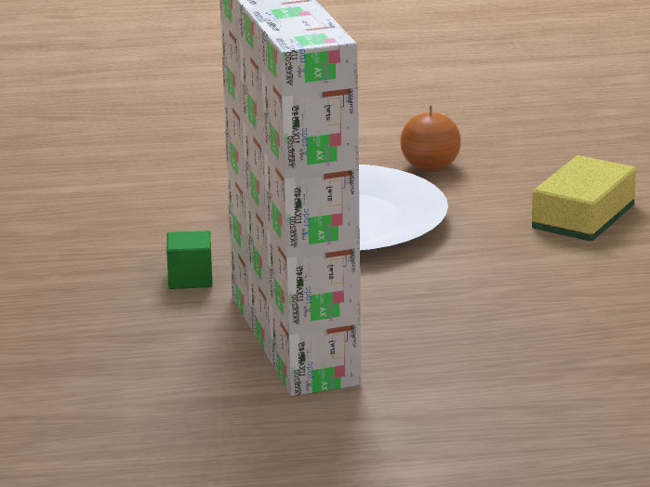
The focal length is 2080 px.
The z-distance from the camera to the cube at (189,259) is 1.86 metres.
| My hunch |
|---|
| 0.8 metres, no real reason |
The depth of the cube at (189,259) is 1.86 metres.
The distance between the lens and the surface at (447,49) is 2.43 metres.
